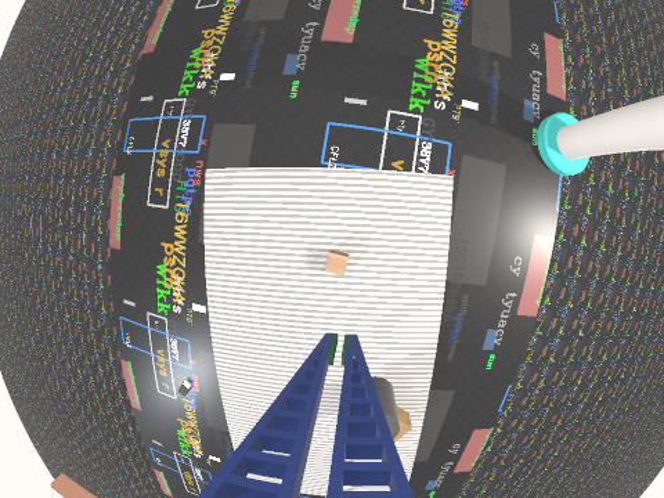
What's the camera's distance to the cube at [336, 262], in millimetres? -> Around 340 mm.
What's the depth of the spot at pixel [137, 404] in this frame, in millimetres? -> Close to 448 mm.
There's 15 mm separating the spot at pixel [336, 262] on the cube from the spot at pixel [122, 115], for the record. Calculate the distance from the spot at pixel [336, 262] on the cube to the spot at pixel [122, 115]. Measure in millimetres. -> It looks closer to 1613 mm, so I'd double-check that 15 mm.
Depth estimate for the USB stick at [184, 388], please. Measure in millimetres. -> 414 mm, roughly.
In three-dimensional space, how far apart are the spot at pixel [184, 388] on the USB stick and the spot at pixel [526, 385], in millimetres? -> Approximately 1552 mm.
